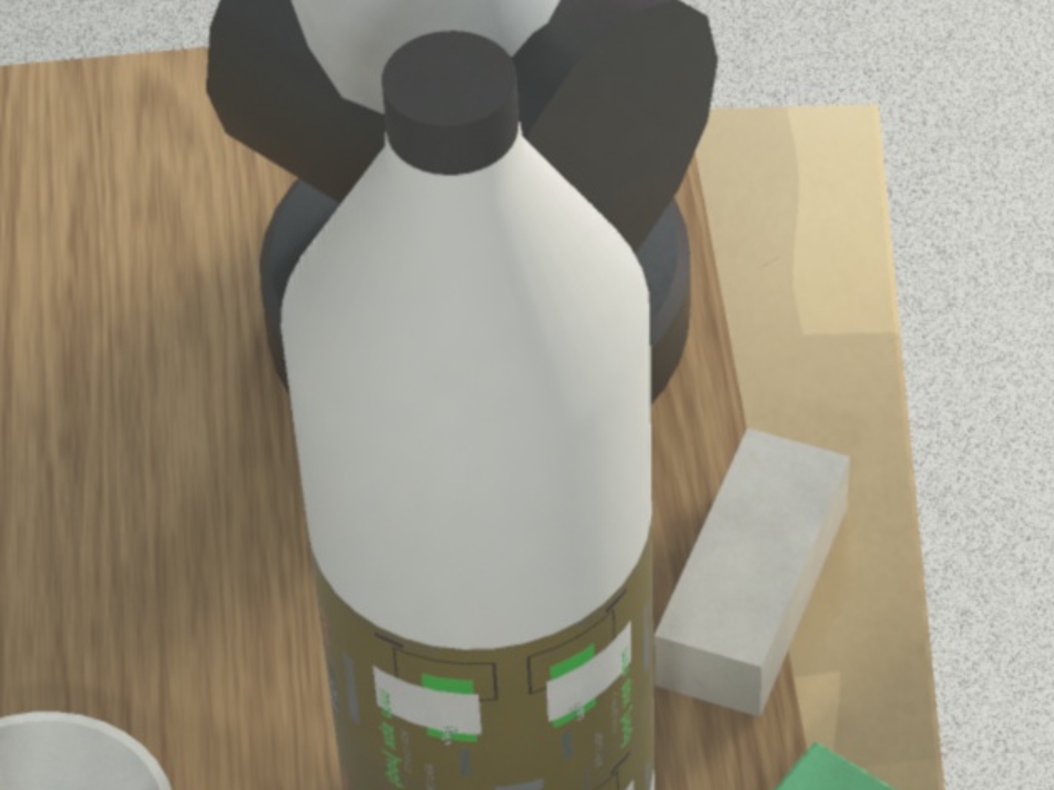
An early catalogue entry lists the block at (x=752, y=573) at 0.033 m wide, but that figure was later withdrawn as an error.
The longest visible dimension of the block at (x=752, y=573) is 0.087 m.
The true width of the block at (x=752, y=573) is 0.038 m.
